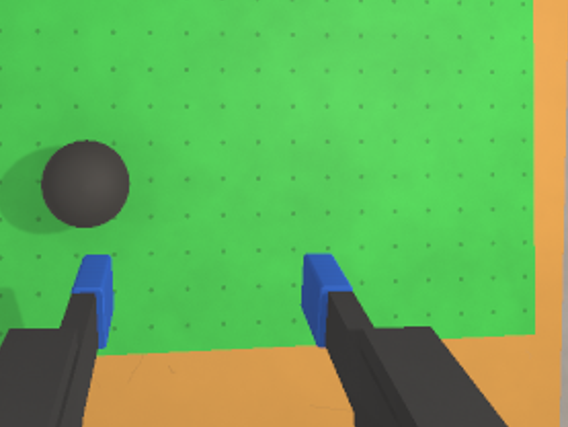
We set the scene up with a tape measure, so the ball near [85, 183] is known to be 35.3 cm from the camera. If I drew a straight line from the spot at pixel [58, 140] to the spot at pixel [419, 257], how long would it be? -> Approximately 34.9 cm.
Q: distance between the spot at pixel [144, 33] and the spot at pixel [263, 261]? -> Approximately 23.1 cm.
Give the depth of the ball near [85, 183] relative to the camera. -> 35.3 cm.
